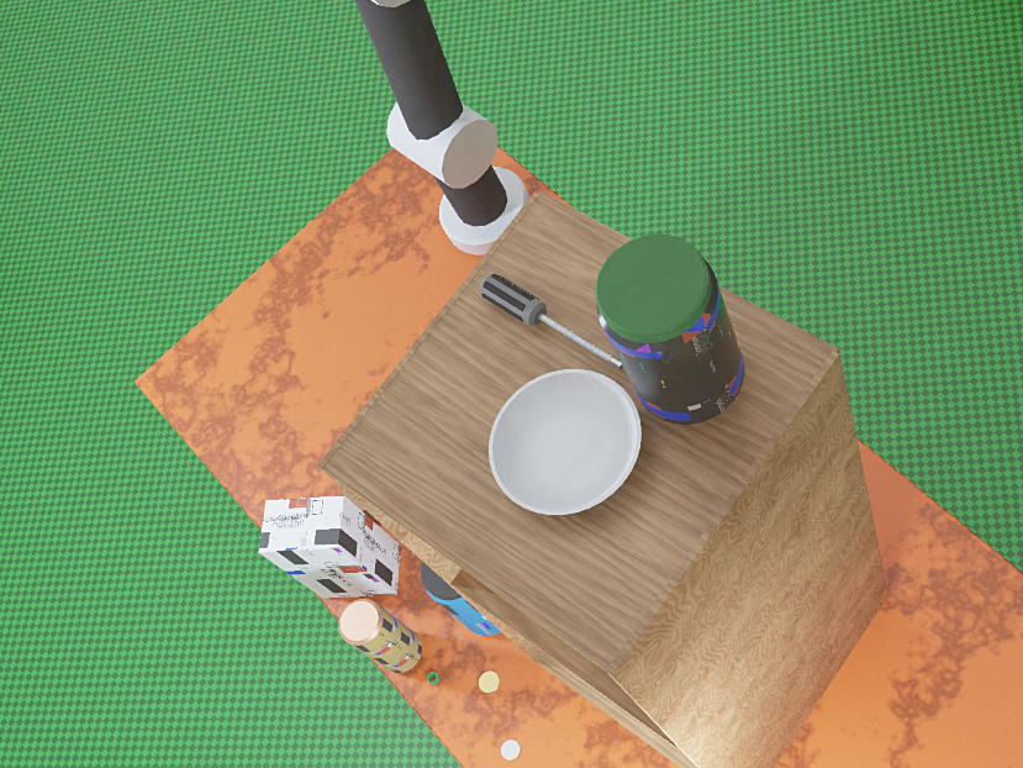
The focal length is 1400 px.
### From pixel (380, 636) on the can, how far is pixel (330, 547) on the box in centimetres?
11.4

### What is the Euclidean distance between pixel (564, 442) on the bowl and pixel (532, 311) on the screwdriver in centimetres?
11

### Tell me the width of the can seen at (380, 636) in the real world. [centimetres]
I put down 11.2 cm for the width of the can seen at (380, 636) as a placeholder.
5.1

